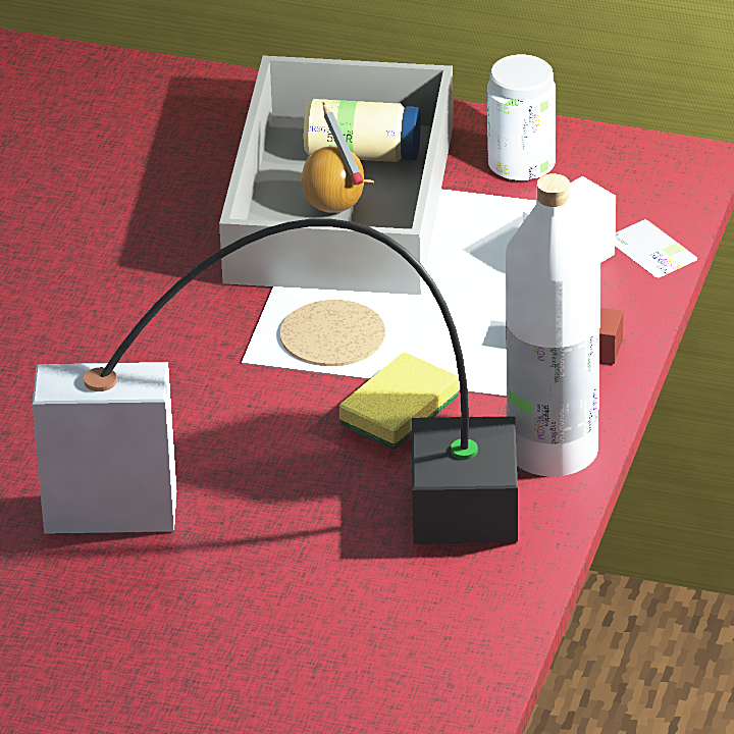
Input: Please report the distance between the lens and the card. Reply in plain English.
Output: Relative to the camera, the card sits at a depth of 435 cm.
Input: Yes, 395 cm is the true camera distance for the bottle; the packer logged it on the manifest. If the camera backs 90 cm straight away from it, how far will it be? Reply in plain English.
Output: It works out to 485 cm.
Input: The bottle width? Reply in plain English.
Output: Edge to edge, the bottle spans 9 cm.
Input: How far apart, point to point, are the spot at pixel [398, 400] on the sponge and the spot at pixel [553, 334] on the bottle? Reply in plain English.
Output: A straight line from the spot at pixel [398, 400] on the sponge to the spot at pixel [553, 334] on the bottle would be 22 cm long.
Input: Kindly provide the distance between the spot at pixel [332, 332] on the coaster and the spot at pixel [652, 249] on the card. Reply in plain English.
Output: As the crow flies, the spot at pixel [332, 332] on the coaster to the spot at pixel [652, 249] on the card is 35 cm.
